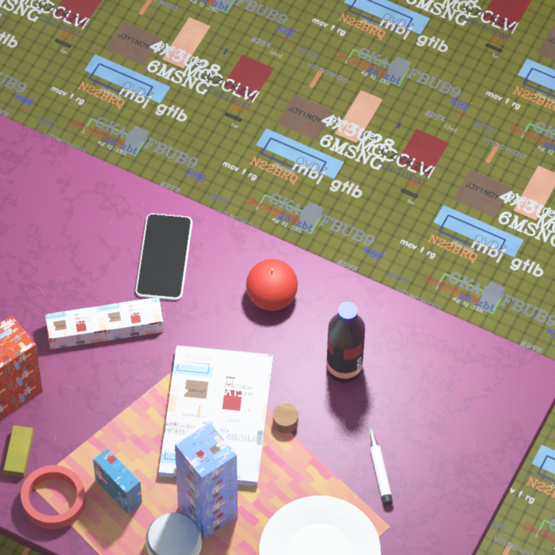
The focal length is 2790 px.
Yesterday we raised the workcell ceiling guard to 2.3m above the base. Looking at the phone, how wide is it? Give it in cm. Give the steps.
Depth: about 455.1 cm
Opposite edges: (141, 253), (187, 260)
Size in pixels = sqrt((187 - 141)^2 + (260 - 253)^2) = 47 px
Physical size = depth * size in pixels / focal length = 455.1 * 47 / 2790 = 7.7 cm
